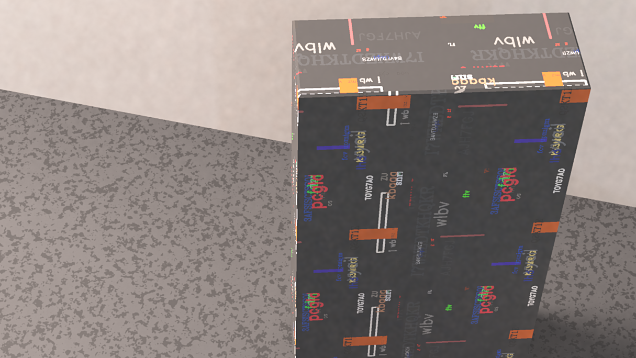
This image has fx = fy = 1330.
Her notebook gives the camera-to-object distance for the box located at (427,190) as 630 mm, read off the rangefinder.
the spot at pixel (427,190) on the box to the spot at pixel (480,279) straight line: 79 mm
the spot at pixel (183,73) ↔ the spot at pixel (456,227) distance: 267 mm
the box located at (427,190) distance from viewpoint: 630 mm
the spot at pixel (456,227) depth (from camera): 652 mm
